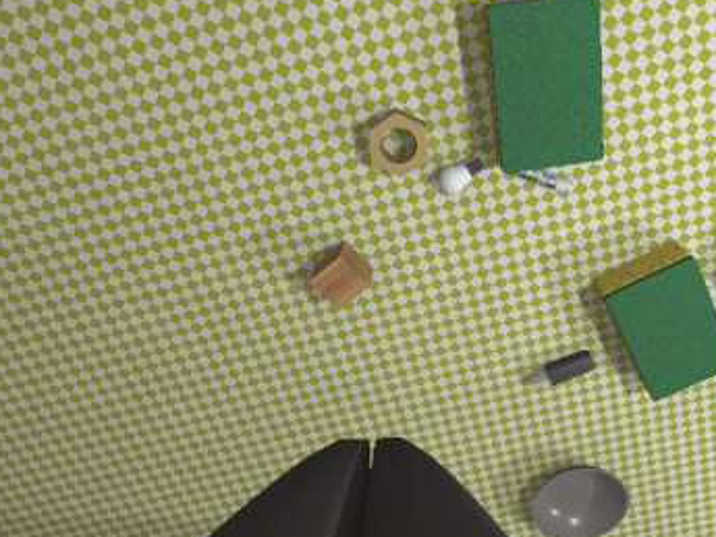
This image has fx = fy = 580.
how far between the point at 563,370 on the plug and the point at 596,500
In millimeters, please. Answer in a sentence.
I'd say 161 mm.

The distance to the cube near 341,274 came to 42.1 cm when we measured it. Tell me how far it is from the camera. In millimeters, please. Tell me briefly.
421 mm, going by the figure you gave.

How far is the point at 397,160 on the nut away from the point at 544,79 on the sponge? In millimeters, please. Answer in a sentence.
It comes to 112 mm.

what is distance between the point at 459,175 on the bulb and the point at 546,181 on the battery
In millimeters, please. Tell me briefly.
Straight line: 64 mm.

